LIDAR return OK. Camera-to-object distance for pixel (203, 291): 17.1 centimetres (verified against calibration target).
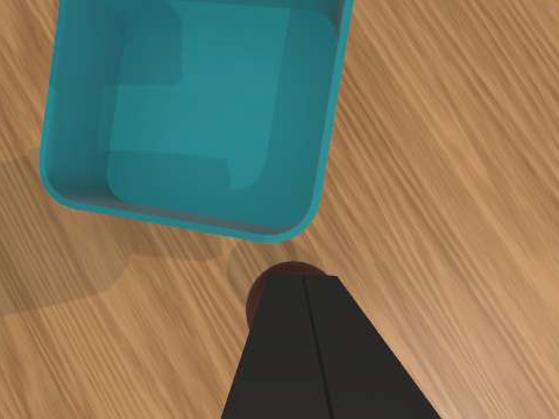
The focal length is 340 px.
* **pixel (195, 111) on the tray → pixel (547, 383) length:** 20.3 centimetres
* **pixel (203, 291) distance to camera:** 17.1 centimetres
